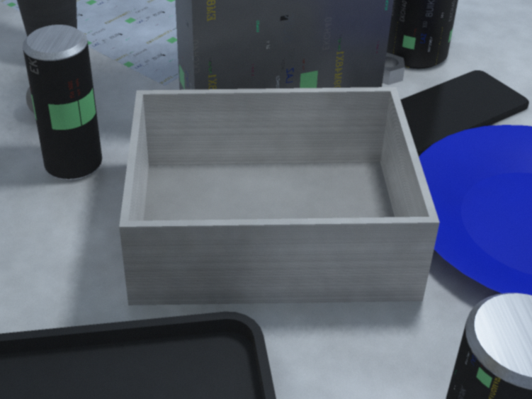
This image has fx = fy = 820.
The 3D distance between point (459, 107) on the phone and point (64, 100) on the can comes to 15.3 inches.
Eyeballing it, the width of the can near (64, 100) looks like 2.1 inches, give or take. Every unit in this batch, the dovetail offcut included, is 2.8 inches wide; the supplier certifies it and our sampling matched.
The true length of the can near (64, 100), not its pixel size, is 5.5 inches.
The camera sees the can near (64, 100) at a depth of 26.8 inches.
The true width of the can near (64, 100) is 2 inches.
